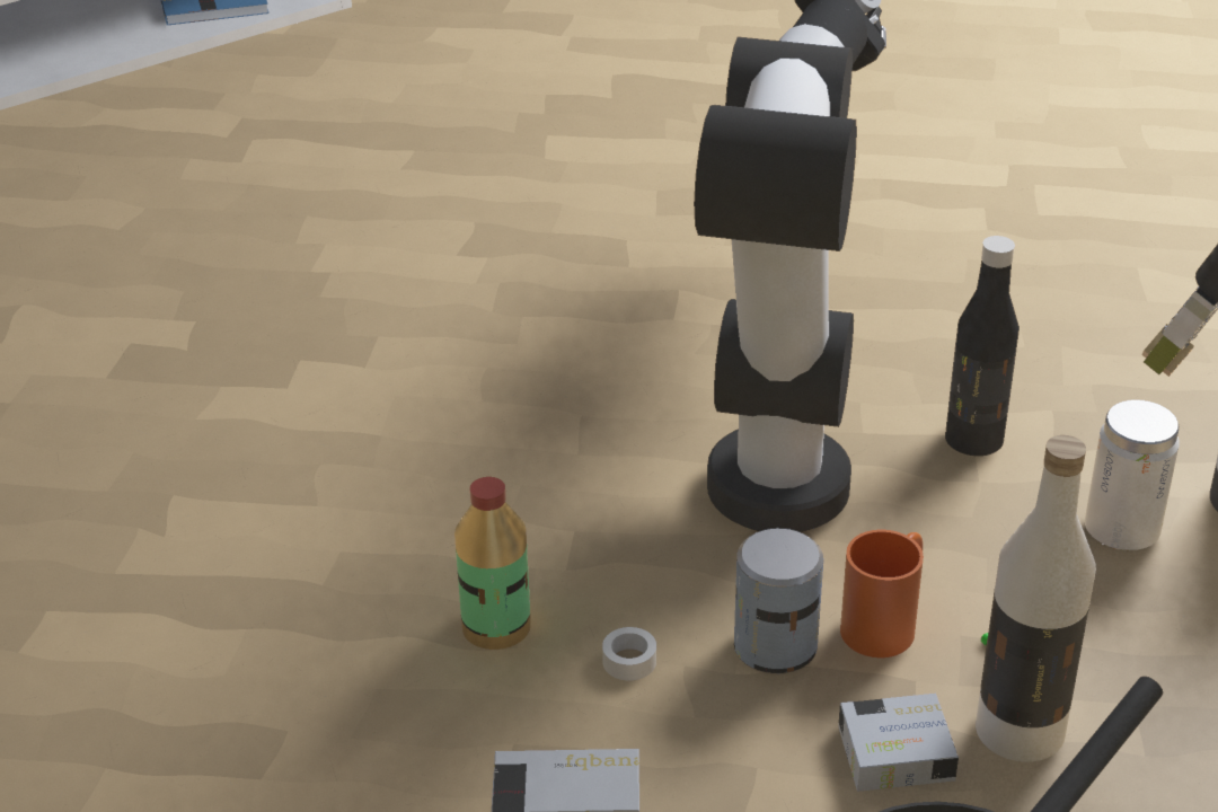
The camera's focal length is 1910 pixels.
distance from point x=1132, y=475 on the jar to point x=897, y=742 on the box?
It's about 0.37 m.
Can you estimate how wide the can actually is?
About 0.07 m.
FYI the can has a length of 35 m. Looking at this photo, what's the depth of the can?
I'd estimate 1.61 m.
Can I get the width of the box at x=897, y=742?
roughly 0.09 m
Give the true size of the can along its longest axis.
35 m can't be right. It looks like about 0.13 m.
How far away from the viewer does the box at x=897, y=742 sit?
1.56 m or so.
